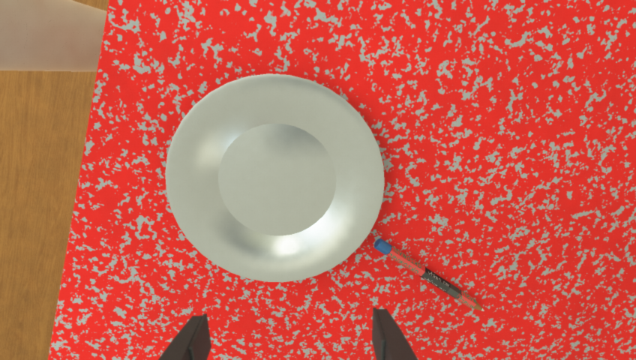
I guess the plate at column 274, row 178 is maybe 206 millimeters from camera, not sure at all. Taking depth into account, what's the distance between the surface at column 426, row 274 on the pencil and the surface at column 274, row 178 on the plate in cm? About 16.5 centimeters
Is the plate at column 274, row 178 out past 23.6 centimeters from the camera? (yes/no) Yes
